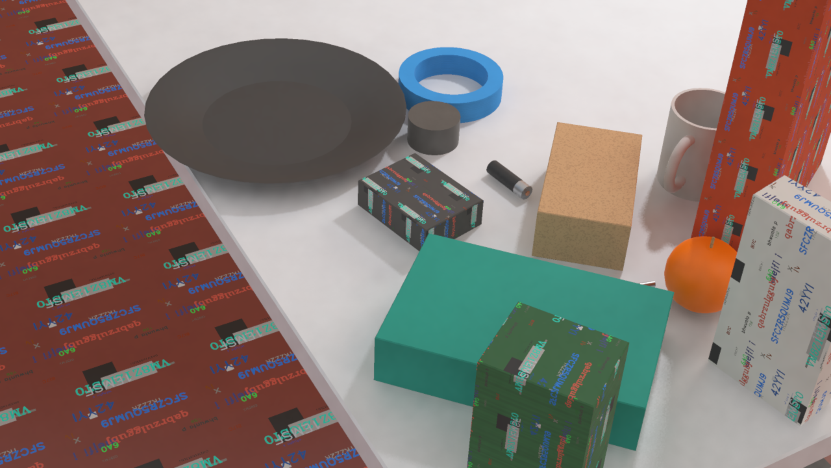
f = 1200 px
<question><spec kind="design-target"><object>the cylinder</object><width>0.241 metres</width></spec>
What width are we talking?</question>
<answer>0.049 metres</answer>
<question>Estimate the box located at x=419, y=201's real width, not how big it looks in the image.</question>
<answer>0.098 metres</answer>
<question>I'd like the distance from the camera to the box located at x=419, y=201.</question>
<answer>1.051 metres</answer>
